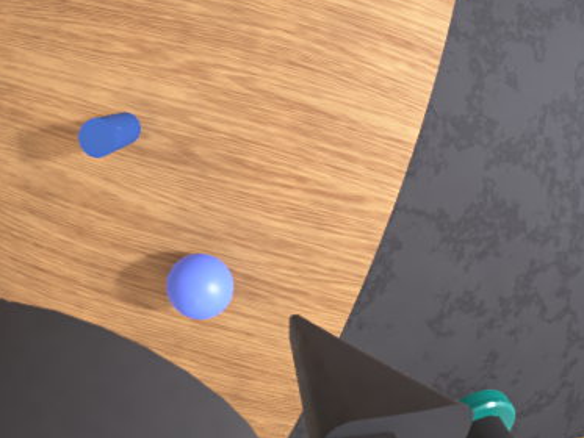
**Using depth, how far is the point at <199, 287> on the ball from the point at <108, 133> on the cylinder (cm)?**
10.2

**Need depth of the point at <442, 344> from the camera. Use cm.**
31.3

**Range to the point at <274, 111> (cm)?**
24.2

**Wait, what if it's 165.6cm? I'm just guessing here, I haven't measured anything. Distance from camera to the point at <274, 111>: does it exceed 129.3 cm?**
no

